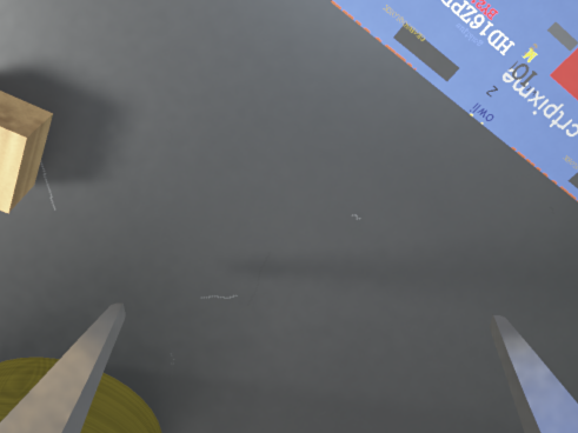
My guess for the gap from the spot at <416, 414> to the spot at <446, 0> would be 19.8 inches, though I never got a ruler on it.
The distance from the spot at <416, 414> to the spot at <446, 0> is 5.9 inches.
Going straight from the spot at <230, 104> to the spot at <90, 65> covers 1.5 inches.
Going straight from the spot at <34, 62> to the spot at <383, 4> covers 3.6 inches.
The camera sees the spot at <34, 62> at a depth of 6 inches.
